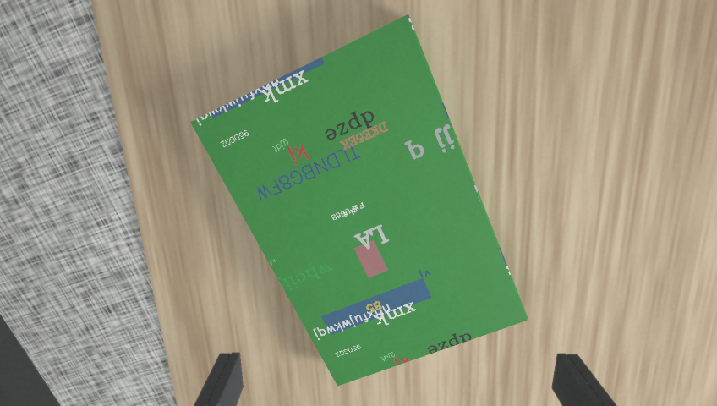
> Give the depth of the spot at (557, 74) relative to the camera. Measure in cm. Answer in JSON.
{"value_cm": 23.9}
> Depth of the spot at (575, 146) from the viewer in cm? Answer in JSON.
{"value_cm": 25}
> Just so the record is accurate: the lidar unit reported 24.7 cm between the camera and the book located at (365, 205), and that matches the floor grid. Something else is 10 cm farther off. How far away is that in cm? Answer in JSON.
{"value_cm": 34.7}
